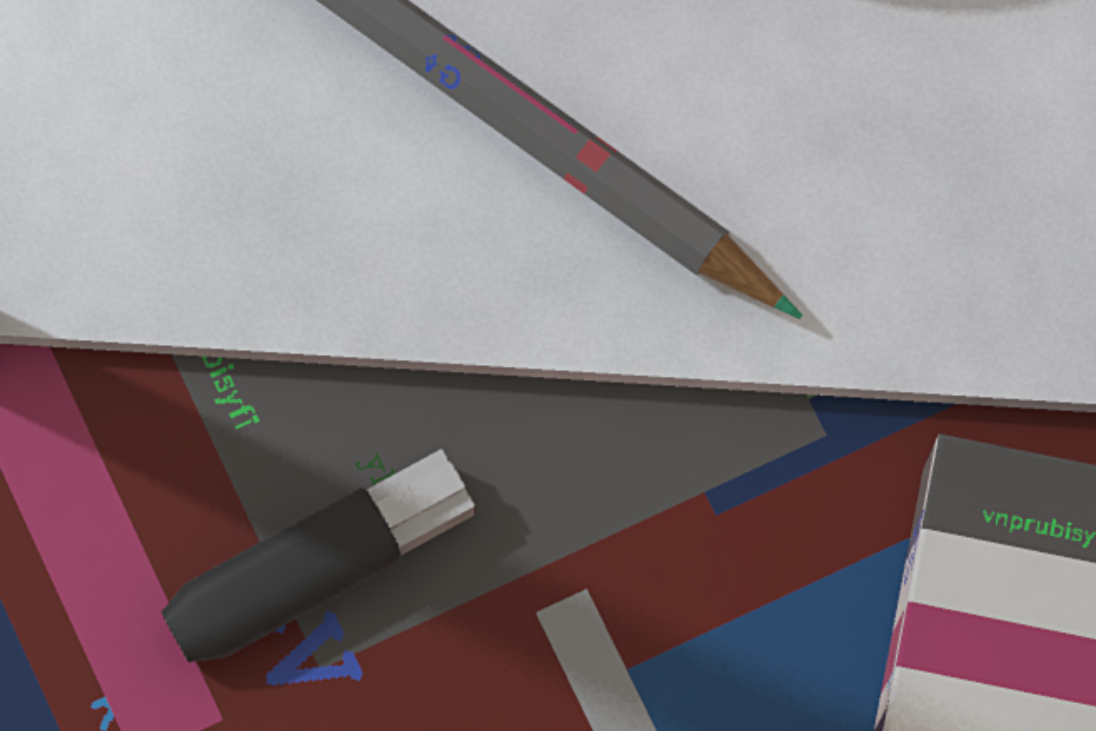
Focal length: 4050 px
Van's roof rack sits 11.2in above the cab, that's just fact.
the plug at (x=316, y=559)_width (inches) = 0.5
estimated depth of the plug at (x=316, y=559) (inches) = 27.2
